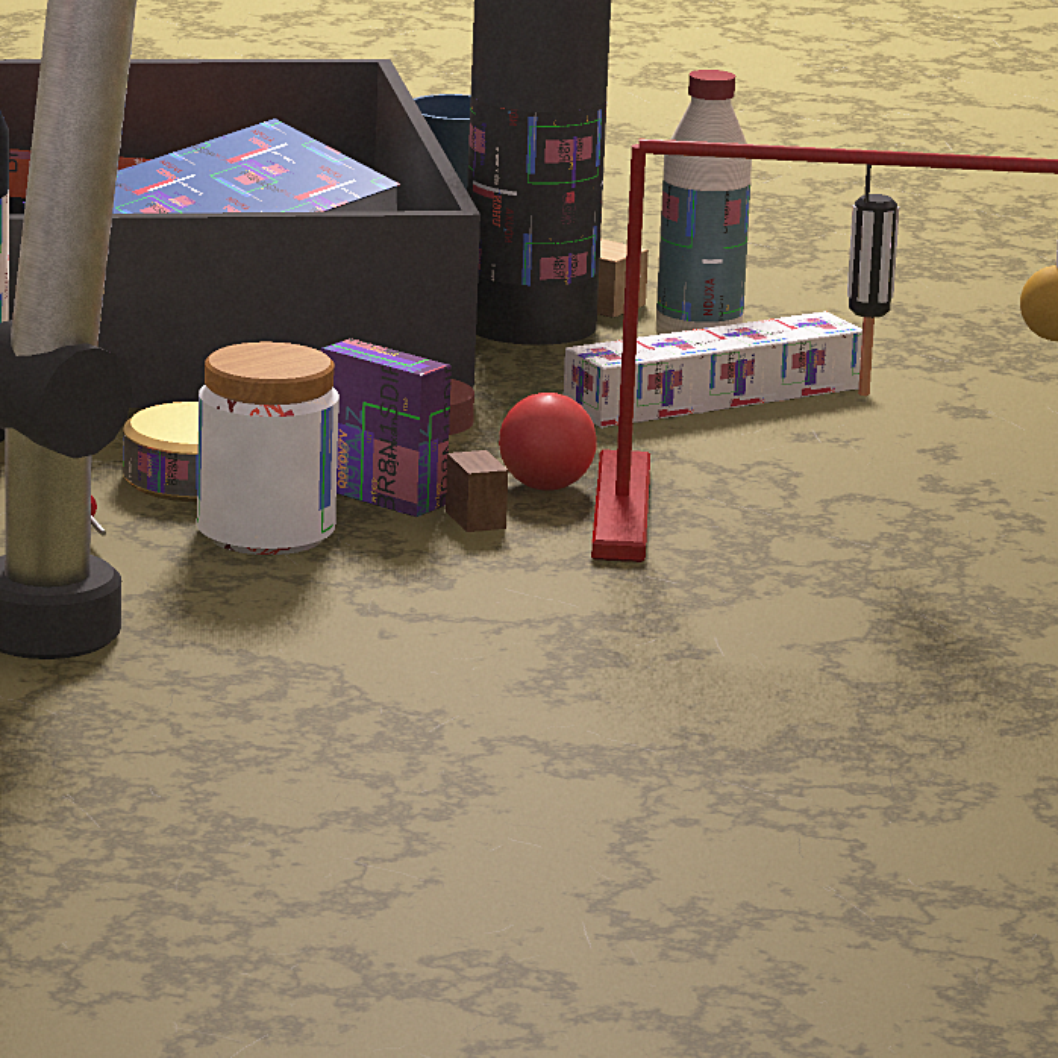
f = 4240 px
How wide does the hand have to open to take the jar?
8 centimetres

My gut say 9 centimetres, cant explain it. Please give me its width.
8 centimetres

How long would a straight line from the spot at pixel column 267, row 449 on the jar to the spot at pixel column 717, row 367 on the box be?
39 centimetres

